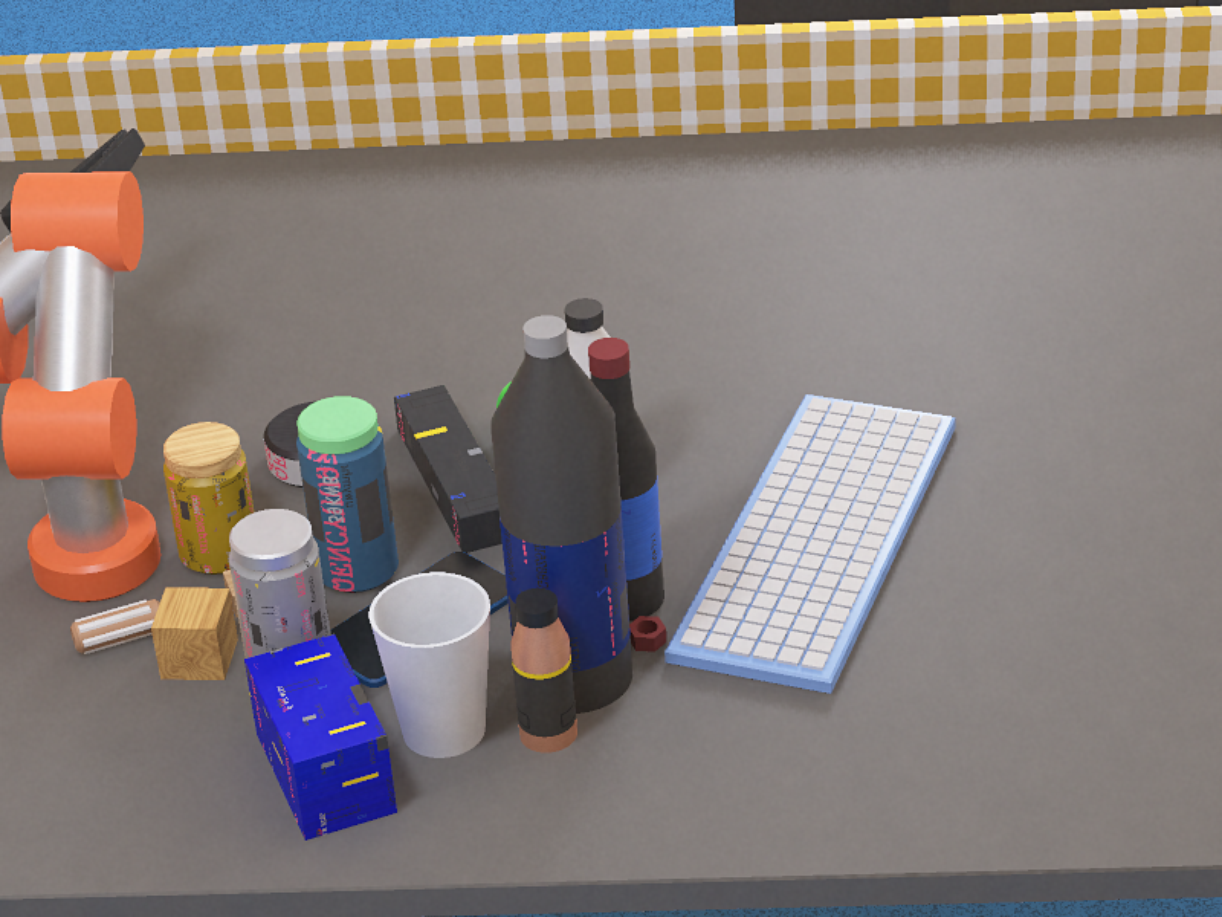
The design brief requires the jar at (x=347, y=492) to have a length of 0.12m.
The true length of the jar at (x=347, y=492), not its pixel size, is 0.16m.
